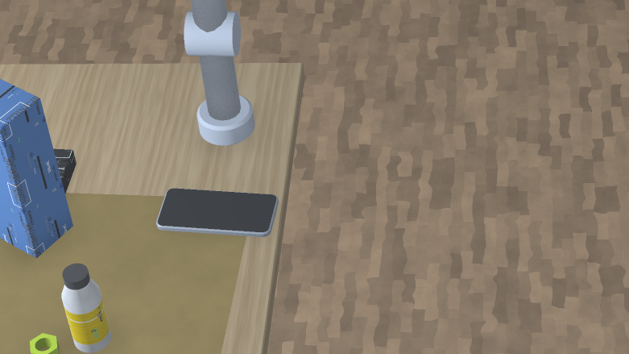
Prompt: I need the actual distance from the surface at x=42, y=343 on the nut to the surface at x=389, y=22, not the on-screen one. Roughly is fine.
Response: About 6 feet, straight-line.

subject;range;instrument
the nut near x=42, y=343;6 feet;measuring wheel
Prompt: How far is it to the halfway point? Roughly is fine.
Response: It works out to 3 feet.

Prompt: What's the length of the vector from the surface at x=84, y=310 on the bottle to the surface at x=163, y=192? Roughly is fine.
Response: It comes to 1 foot.

